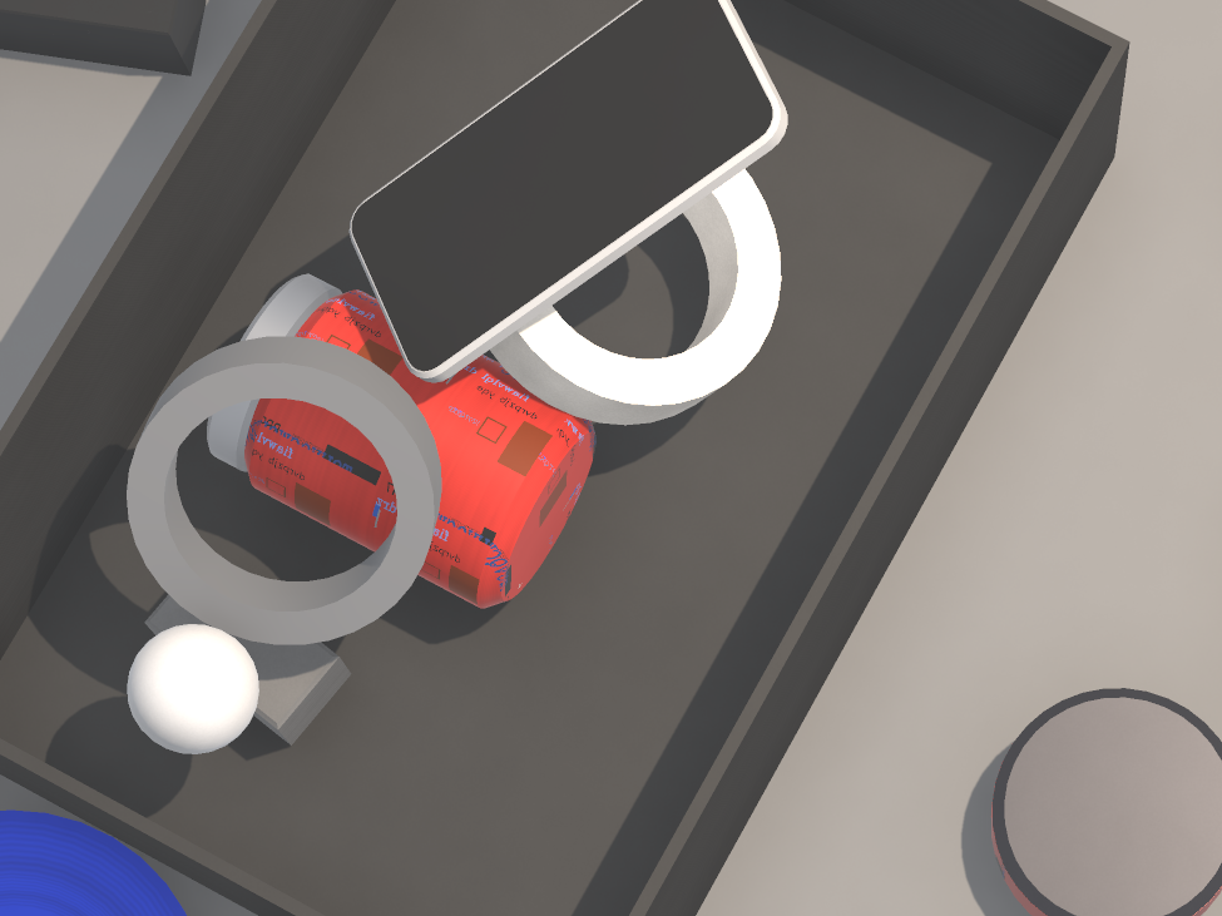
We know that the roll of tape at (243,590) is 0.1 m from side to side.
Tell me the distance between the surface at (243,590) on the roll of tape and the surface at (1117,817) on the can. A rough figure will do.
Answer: 0.3 m
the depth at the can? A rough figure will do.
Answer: 1.4 m
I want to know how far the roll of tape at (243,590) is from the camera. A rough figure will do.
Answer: 1.4 m
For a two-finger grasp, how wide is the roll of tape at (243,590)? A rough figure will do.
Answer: 0.1 m
